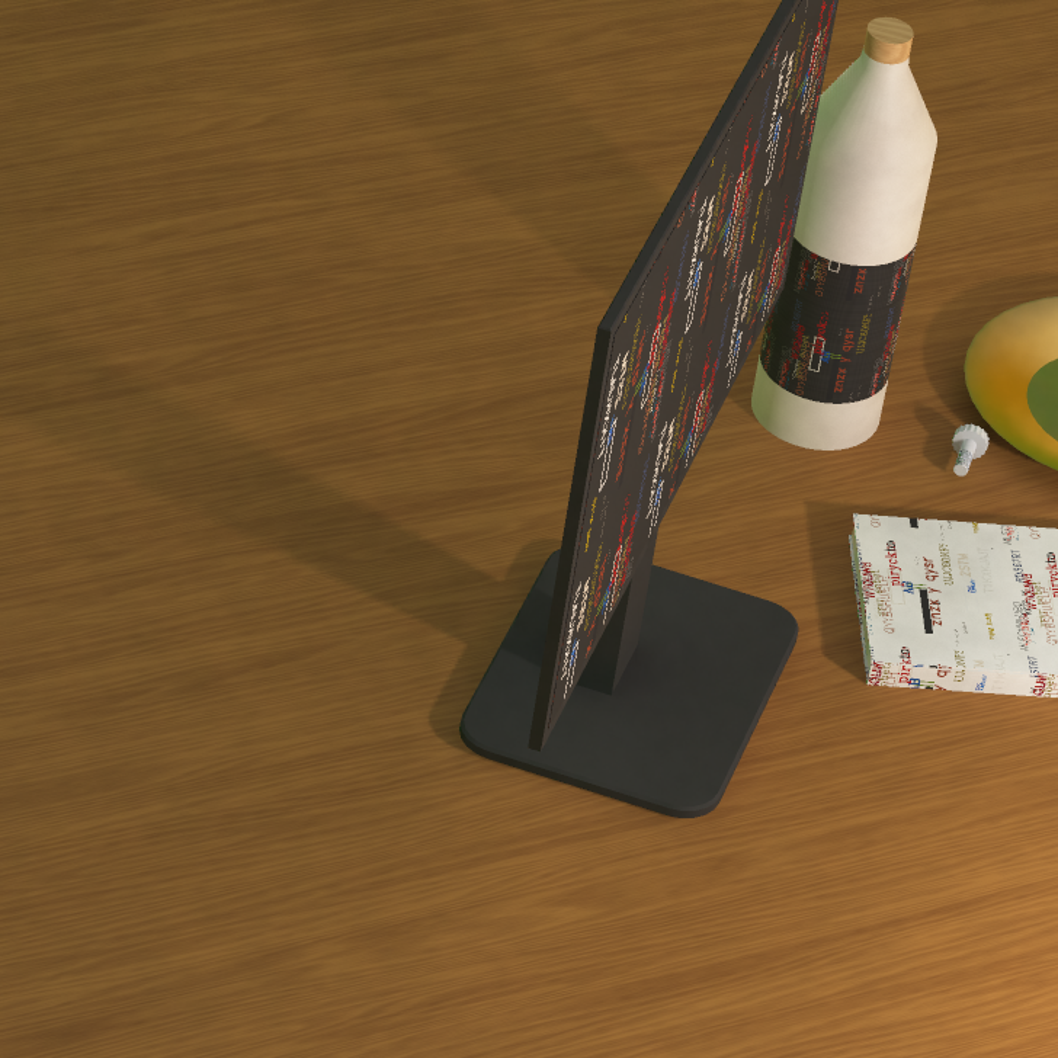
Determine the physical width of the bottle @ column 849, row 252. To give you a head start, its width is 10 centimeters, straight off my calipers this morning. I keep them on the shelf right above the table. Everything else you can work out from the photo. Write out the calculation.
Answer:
True size = 10.0 cm (from the question)
There's nothing to calculate: the width is 10.0 cm.
